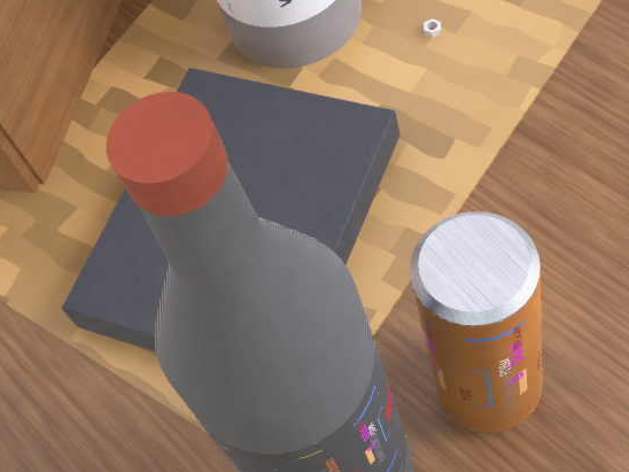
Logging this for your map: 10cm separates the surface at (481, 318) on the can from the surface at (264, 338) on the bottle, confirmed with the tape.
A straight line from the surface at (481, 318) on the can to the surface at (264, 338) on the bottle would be 10cm long.
